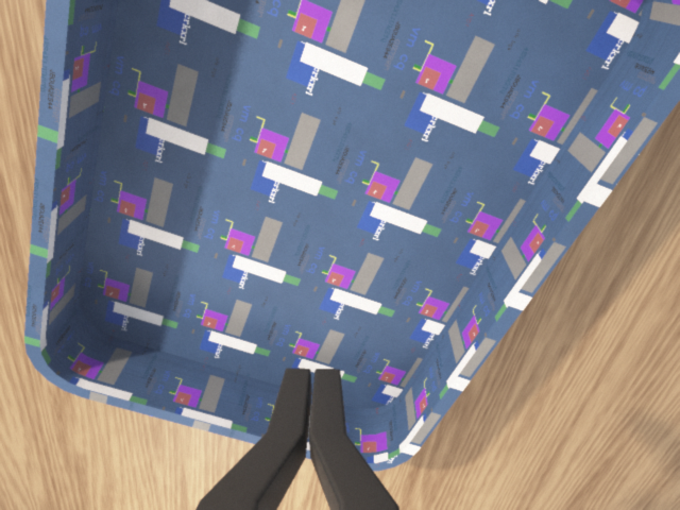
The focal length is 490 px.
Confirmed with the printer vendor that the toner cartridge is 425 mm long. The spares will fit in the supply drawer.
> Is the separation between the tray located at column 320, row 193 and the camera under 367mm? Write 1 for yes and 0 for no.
1
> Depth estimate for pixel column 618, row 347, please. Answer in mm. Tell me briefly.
The depth is 300mm.
